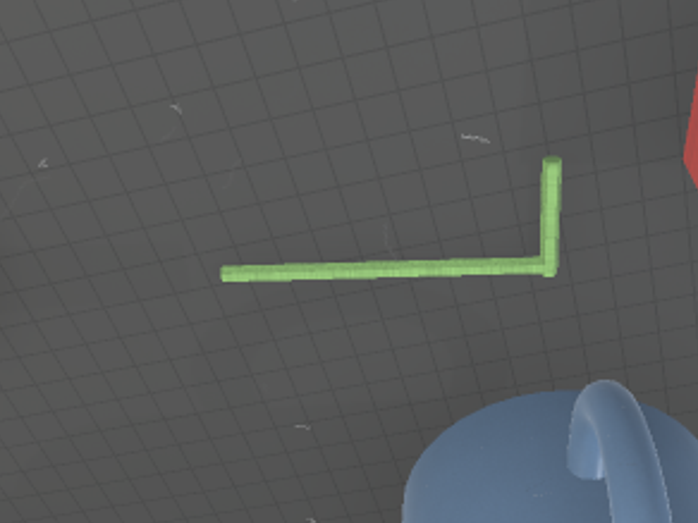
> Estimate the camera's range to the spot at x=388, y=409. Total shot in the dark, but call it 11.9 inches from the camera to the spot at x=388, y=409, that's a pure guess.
9.1 inches.
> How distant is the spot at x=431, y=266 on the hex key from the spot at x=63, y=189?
3.3 inches.
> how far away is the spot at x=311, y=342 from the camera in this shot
8.7 inches.
